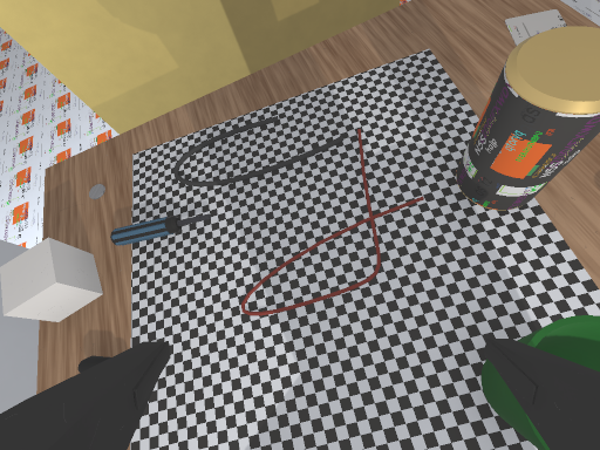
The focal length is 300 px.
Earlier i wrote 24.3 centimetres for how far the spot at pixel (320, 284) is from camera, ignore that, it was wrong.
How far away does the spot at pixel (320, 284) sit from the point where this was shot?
26.9 centimetres.
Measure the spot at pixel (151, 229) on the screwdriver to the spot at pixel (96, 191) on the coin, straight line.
12.4 centimetres.
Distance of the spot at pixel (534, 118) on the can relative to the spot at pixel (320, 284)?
18.9 centimetres.
